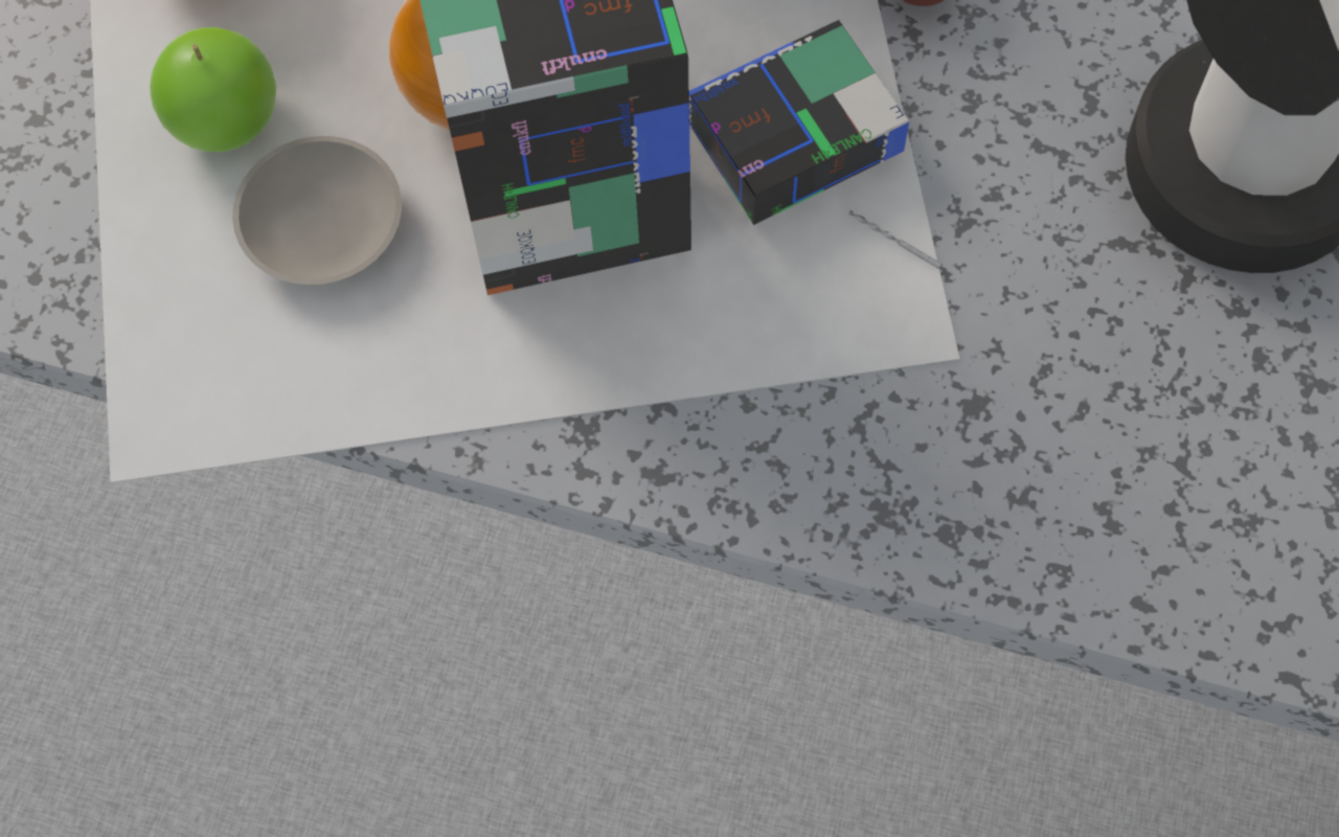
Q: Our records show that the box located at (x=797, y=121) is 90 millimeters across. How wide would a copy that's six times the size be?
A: 540 millimeters
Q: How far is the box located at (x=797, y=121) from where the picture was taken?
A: about 955 millimeters
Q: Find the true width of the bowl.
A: about 81 millimeters
